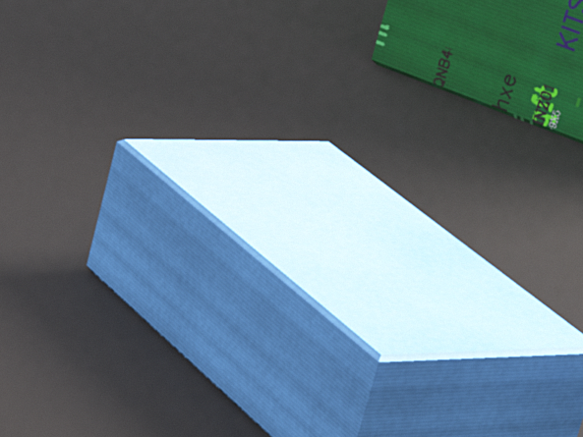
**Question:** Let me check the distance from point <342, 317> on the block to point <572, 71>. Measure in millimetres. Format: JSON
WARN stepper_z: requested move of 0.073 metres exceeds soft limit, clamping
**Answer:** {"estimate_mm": 151}

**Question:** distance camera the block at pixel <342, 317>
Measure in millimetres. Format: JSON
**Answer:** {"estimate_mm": 337}

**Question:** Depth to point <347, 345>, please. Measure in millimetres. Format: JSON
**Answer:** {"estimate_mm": 334}

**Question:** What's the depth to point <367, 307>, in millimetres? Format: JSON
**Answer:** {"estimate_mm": 341}

